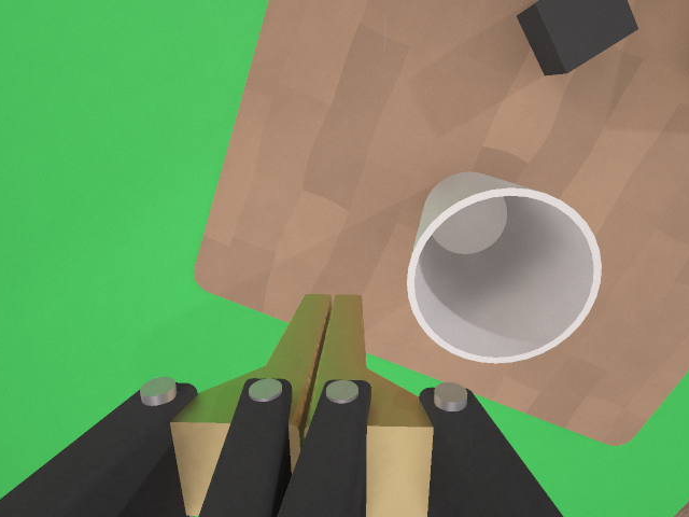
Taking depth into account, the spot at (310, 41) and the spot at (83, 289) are 231 mm apart.
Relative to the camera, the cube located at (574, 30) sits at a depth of 198 mm.
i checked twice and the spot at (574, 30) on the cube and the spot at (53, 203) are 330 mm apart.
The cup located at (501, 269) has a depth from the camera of 251 mm.
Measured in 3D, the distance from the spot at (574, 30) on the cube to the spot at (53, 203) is 330 mm.
